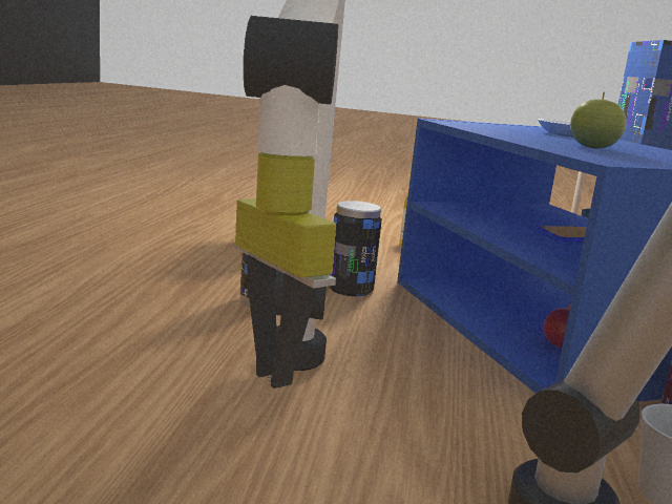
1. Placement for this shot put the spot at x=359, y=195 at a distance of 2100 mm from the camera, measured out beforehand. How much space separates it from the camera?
2100 mm
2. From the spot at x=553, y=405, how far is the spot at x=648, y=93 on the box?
999 mm
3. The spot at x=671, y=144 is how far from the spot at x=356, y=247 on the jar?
713 mm
